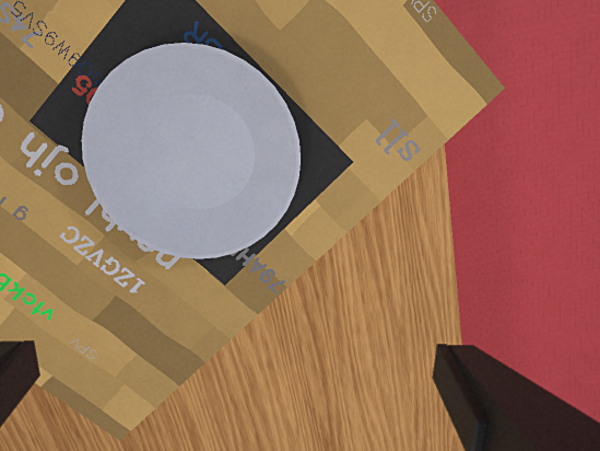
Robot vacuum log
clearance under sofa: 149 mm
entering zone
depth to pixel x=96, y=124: 330 mm
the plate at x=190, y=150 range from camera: 353 mm
